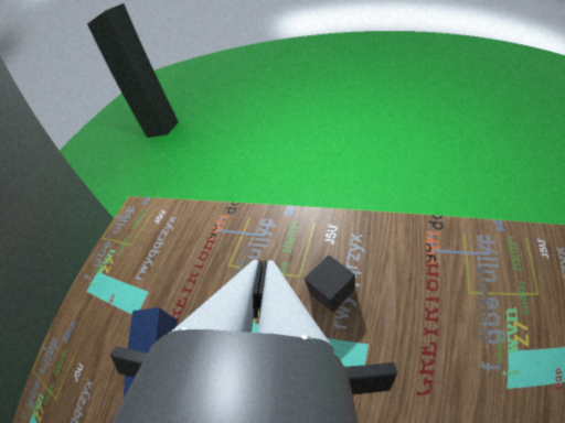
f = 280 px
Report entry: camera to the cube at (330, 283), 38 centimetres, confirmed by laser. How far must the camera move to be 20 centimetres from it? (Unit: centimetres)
18 centimetres
